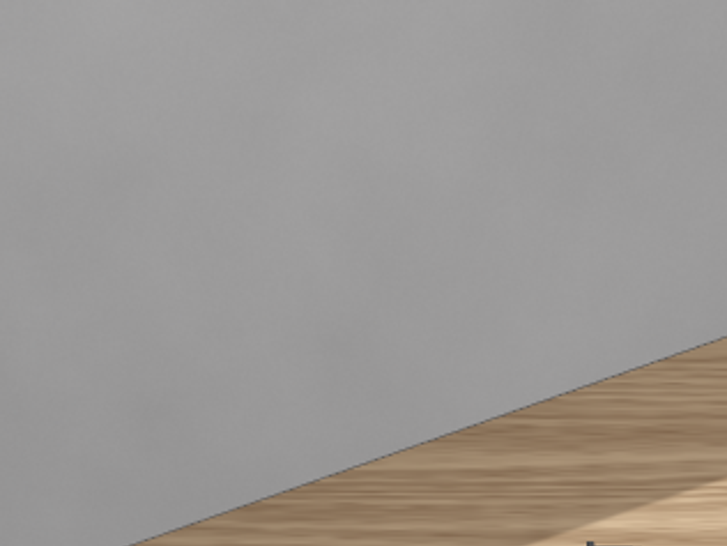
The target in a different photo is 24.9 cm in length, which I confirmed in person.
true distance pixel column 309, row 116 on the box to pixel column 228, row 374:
5.7 cm
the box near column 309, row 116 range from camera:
19 cm
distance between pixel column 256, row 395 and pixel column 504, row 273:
5.8 cm
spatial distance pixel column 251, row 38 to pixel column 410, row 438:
8.9 cm
